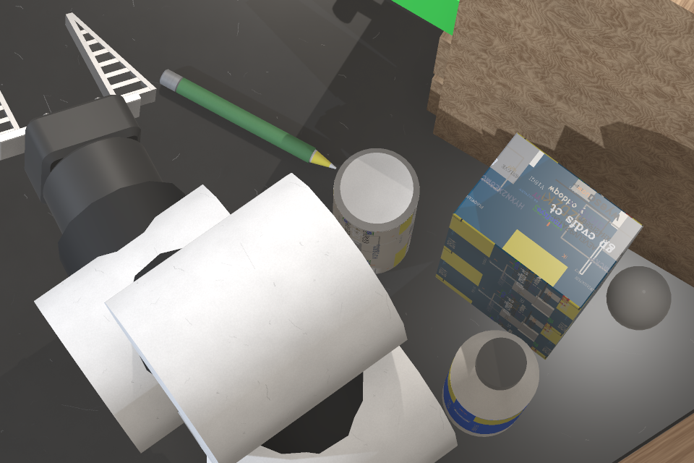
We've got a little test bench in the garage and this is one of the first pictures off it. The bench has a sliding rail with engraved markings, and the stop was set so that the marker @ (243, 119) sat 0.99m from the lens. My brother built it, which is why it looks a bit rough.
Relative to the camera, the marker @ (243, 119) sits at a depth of 0.99m.
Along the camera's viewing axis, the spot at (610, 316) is 0.98m out.
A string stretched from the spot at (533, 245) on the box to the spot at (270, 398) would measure 0.17m.
